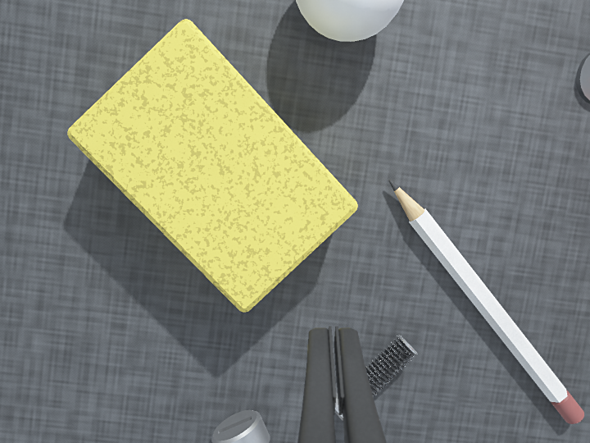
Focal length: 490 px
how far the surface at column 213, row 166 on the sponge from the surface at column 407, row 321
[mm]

About 113 mm.

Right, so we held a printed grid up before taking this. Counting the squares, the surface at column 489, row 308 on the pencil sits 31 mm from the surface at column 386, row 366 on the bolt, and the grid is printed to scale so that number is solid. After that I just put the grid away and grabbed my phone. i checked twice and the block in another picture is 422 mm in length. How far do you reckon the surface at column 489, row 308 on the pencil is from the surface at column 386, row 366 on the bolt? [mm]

31 mm.

